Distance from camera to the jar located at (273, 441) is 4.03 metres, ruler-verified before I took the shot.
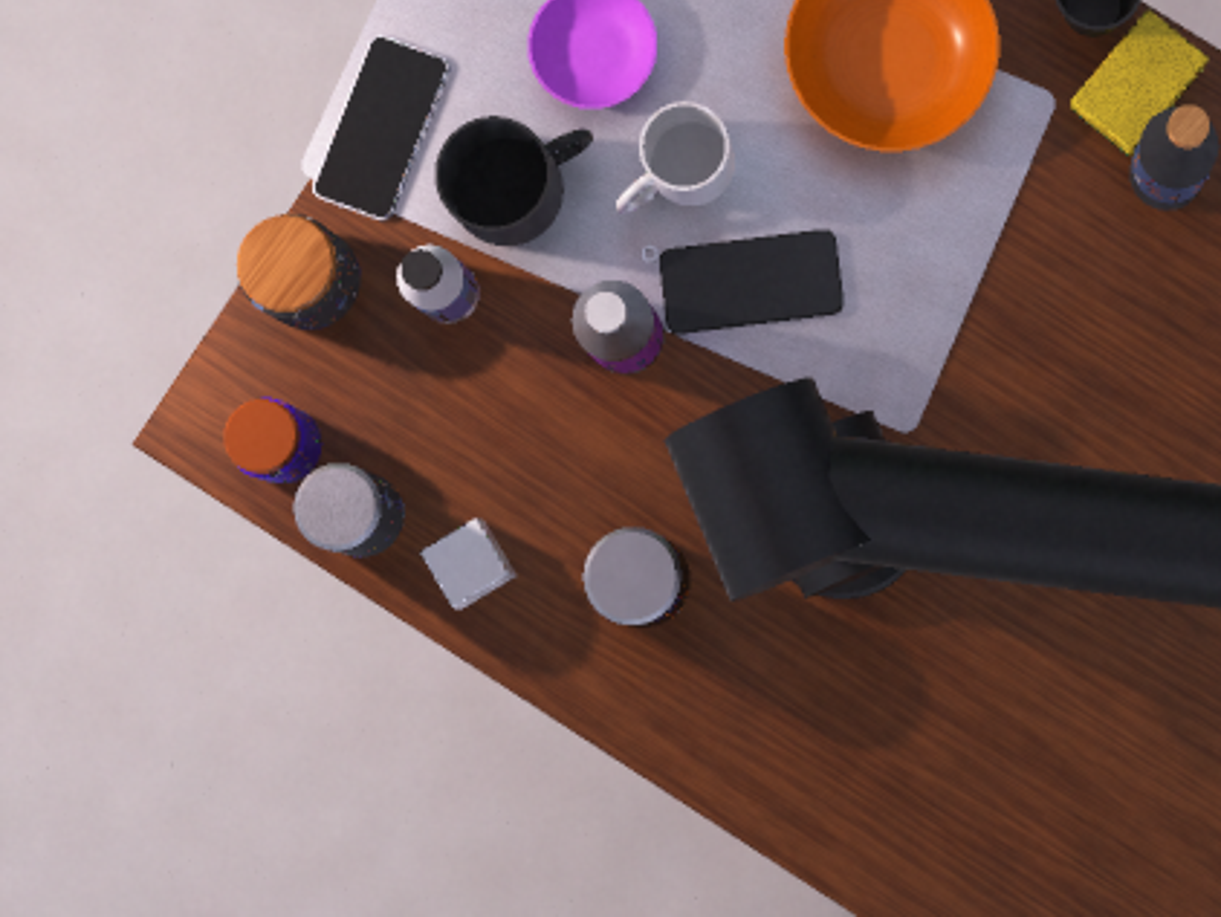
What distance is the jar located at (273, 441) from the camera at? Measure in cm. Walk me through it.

Distance from the camera = 403.0 cm (as stated)
There's nothing to calculate: the depth is 403.0 cm.
